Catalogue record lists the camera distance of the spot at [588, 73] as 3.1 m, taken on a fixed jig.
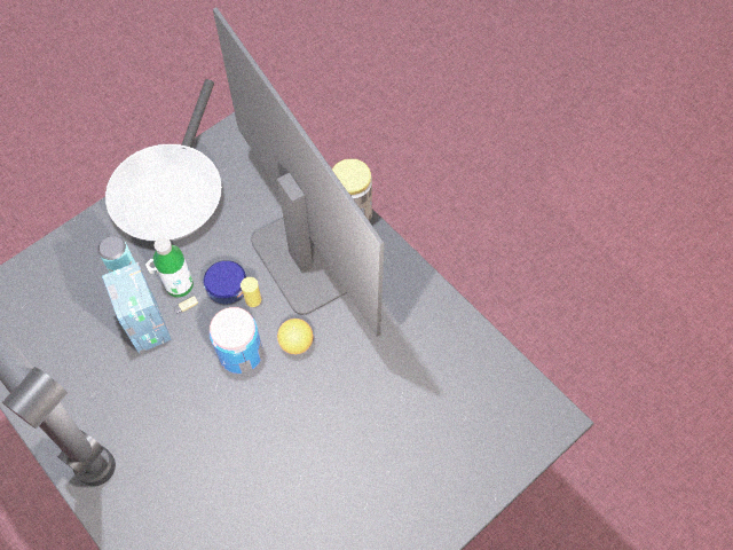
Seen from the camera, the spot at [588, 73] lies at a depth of 3.1 m.
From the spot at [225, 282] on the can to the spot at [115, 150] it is 1.45 m.
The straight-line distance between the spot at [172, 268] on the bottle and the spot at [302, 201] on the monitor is 0.3 m.
